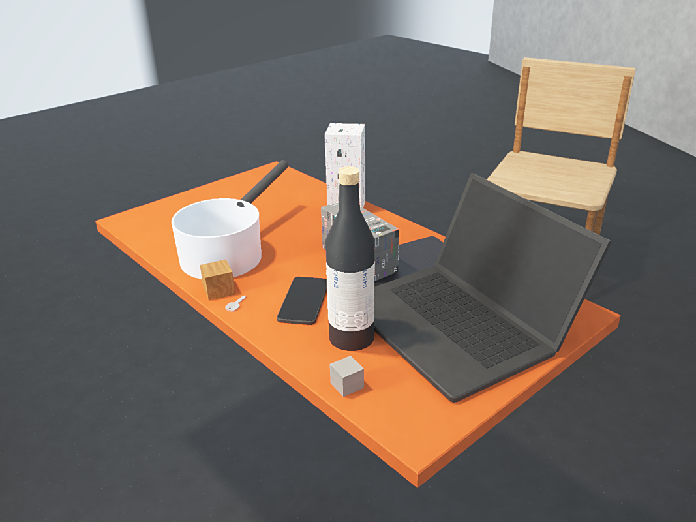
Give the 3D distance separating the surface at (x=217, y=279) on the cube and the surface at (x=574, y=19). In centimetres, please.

about 443.2 centimetres

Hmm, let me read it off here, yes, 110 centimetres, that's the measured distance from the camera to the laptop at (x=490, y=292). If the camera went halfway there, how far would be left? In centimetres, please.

55 centimetres

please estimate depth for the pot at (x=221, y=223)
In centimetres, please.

about 132 centimetres

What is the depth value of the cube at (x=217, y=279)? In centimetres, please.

about 113.3 centimetres

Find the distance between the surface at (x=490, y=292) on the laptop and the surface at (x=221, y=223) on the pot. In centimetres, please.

about 56 centimetres

